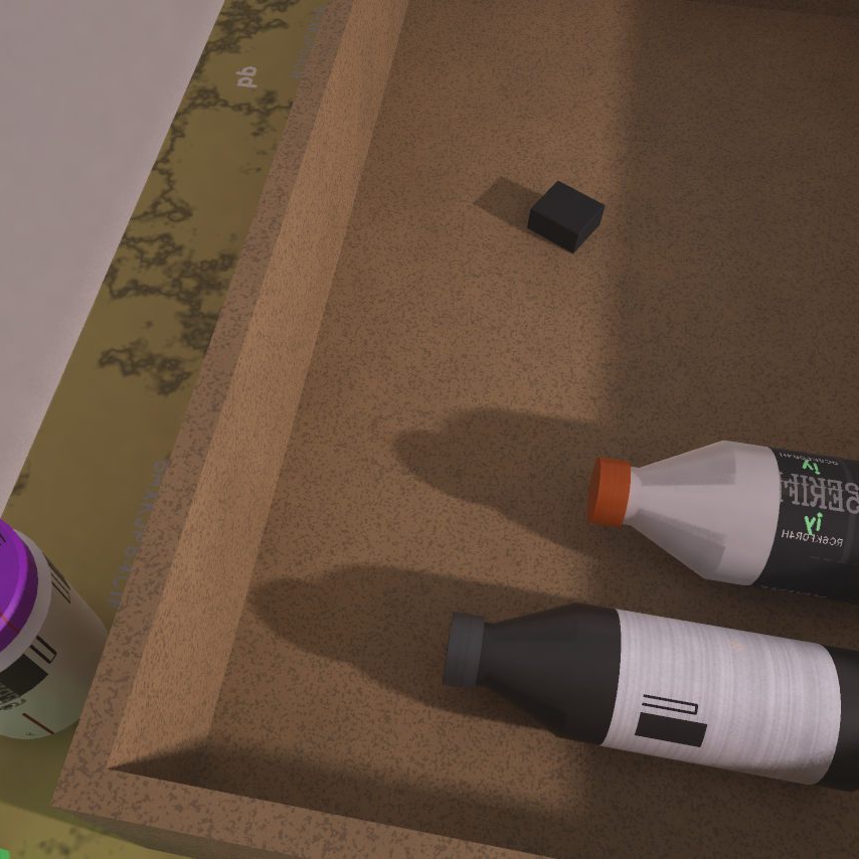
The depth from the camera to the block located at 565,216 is 505 mm.
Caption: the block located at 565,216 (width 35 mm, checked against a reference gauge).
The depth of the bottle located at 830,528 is 359 mm.
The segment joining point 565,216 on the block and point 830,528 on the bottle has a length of 225 mm.
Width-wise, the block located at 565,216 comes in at 35 mm.
